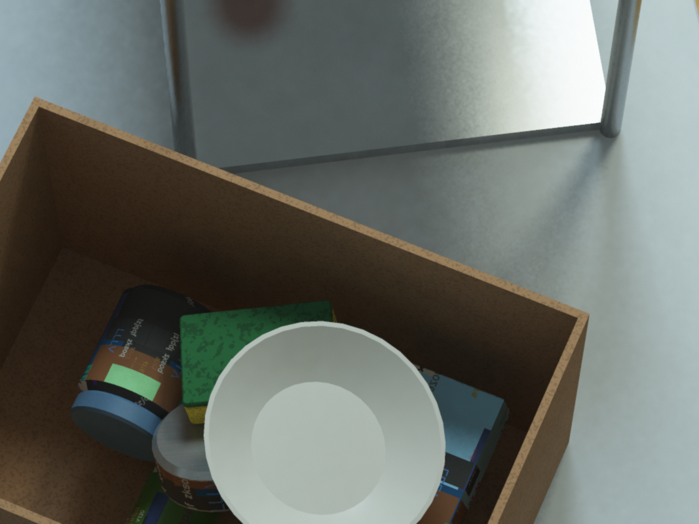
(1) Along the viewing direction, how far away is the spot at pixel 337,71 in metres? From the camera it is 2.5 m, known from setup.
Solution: 2.5 m
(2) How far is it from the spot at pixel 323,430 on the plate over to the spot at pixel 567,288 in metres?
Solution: 0.28 m
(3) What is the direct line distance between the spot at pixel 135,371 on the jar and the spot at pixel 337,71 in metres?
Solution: 0.31 m
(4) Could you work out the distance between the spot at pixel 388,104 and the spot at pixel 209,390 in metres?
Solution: 0.32 m
